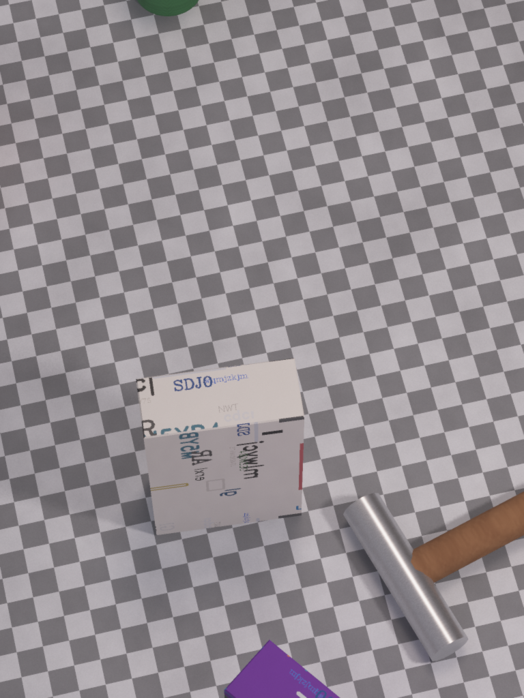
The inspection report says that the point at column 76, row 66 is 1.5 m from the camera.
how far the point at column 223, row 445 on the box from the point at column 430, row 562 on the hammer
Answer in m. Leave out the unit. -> 0.16
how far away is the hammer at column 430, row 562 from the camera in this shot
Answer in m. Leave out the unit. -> 1.31
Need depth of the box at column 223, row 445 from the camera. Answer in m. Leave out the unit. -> 1.24
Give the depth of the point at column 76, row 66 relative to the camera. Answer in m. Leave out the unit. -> 1.5
